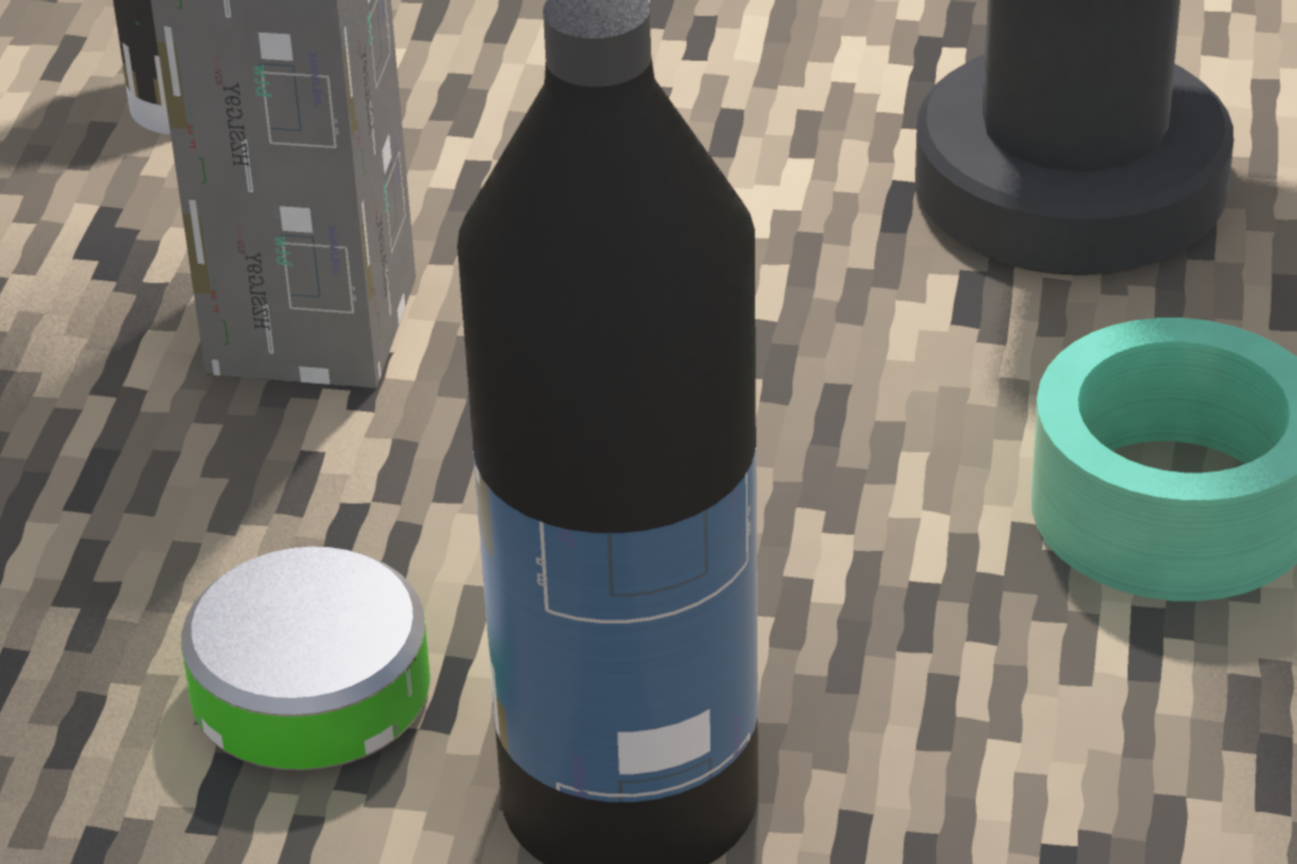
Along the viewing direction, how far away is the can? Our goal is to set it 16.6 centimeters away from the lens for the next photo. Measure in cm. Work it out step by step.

Real size: about 8.3 cm
Endpoints: (185, 670), (426, 646)
Size in the image = sqrt((426 - 185)^2 + (670 - 646)^2) = 242 px
Focal length: about 3210 px
Depth = focal length * real size / size in the image = 3210 * 8.3 / 242 = 110.1 cm
